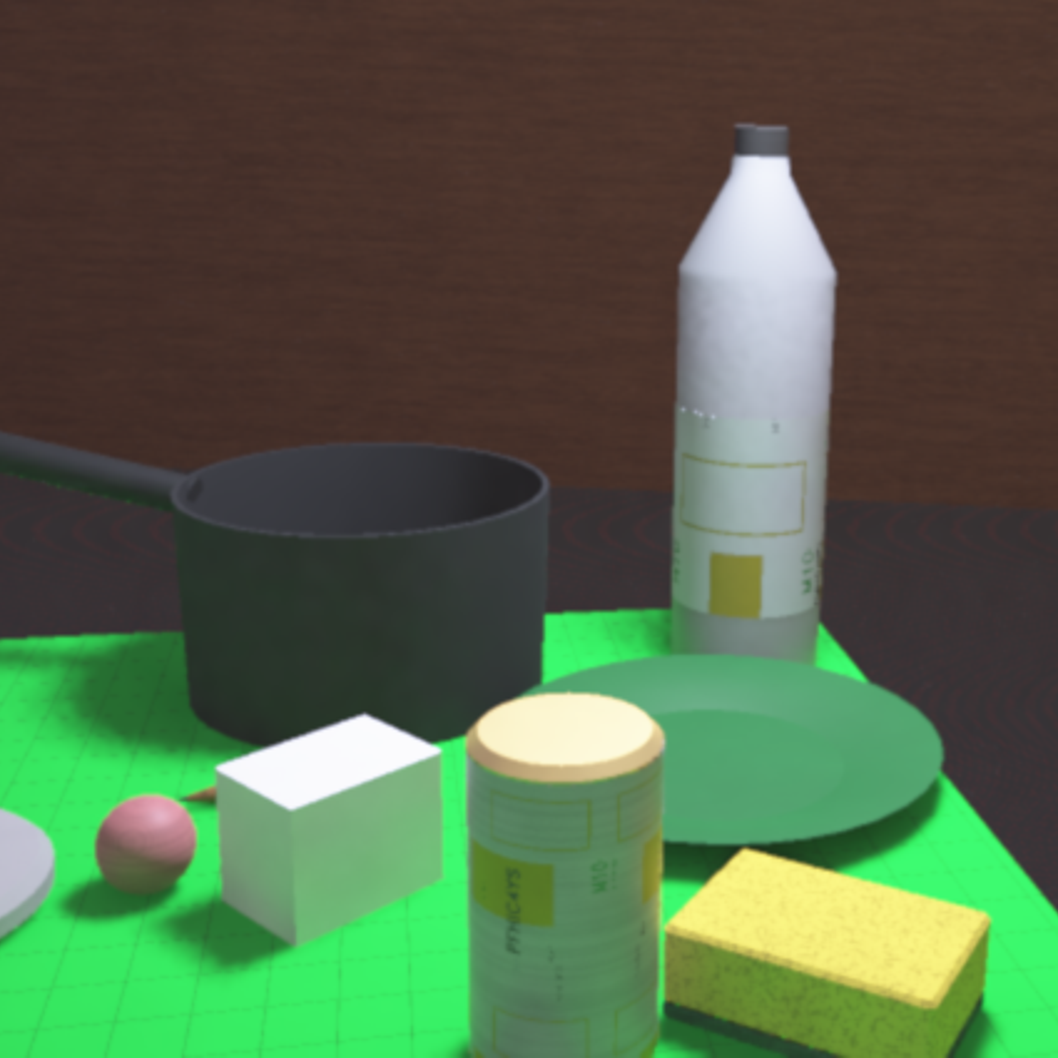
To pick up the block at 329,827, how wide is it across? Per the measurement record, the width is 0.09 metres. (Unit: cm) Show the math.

Real span ≈ 9.0 cm (from the question)
There's nothing to calculate: the width is 9.0 cm.
